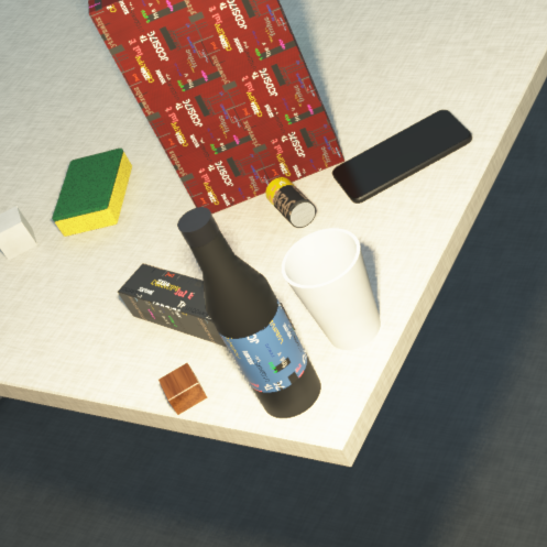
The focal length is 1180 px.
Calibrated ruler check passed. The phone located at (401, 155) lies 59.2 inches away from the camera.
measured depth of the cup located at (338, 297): 48.7 inches.
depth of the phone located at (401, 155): 59.2 inches.
